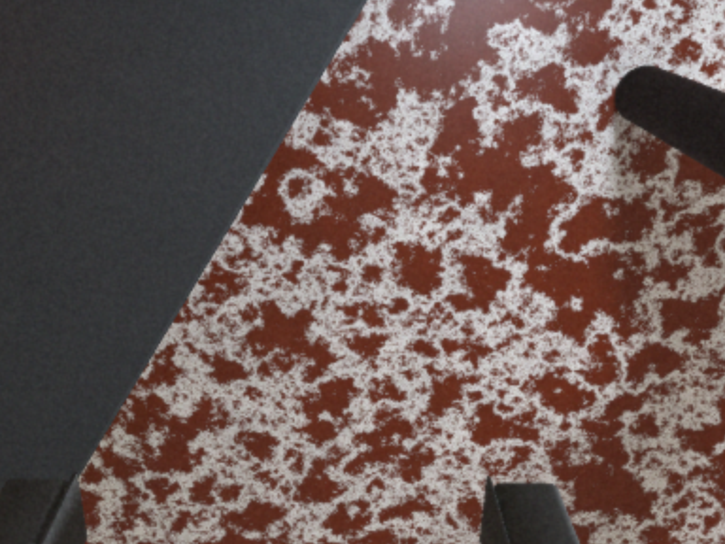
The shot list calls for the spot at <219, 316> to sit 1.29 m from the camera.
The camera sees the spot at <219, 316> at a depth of 1.215 m.
